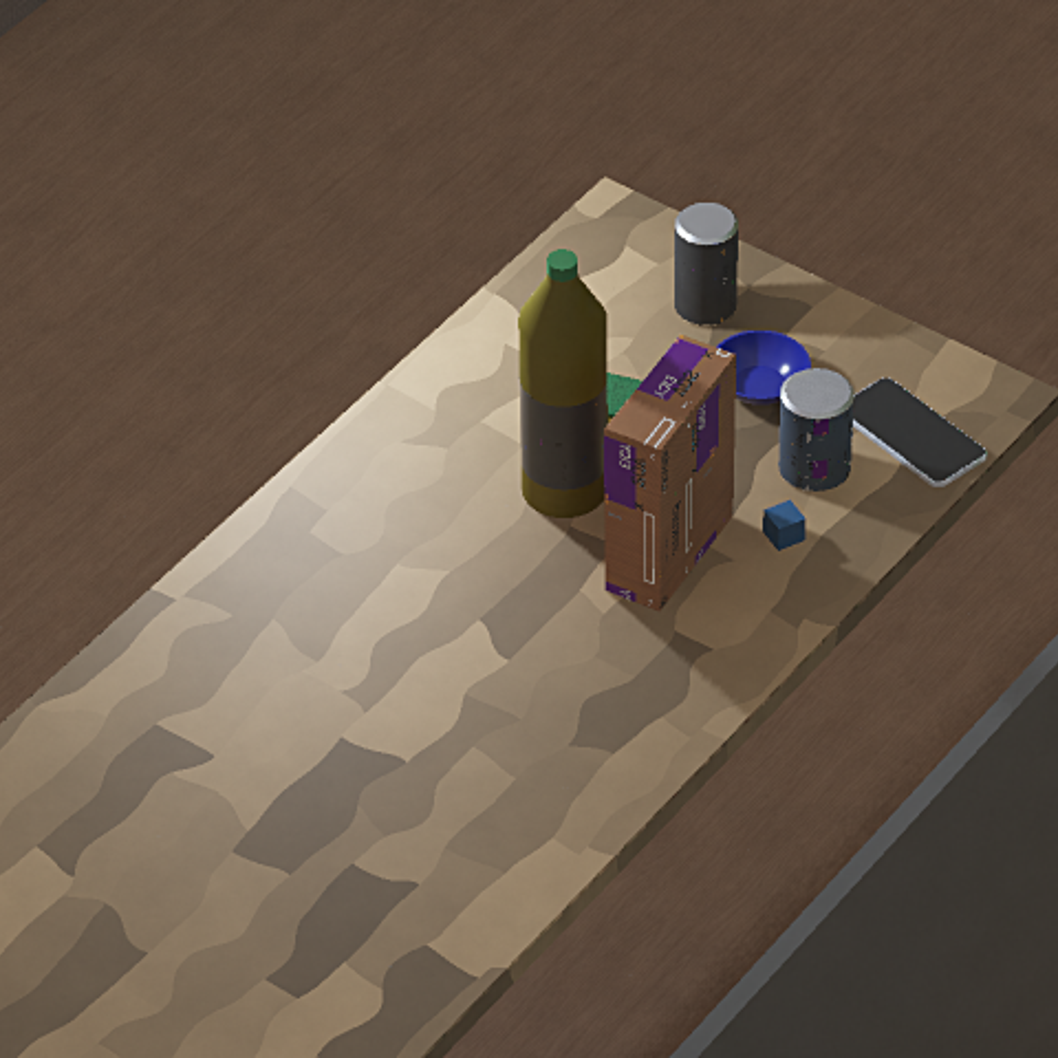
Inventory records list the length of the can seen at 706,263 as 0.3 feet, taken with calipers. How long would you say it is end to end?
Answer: 0.3 feet
